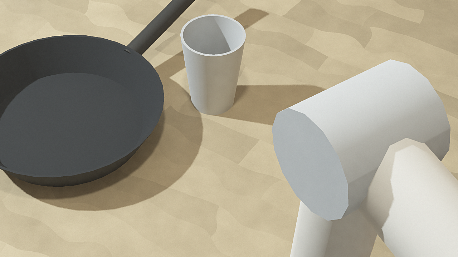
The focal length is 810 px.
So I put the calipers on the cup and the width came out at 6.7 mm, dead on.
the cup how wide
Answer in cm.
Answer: Roughly 6.7 cm. The 6.7 mm figure must have the wrong number or unit.
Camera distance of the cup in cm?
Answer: roughly 94.5 cm
